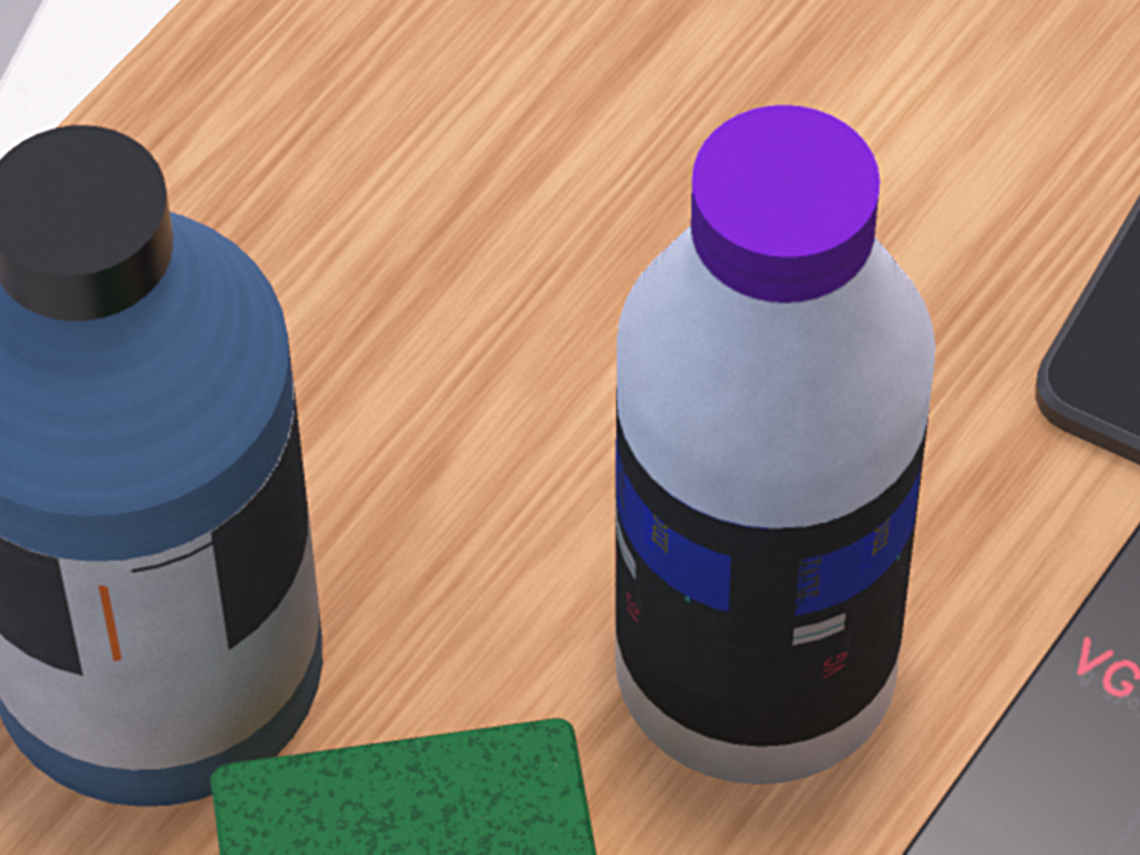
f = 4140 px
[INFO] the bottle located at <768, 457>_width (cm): 5.2
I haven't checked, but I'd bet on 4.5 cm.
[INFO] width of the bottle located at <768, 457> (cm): 5.2
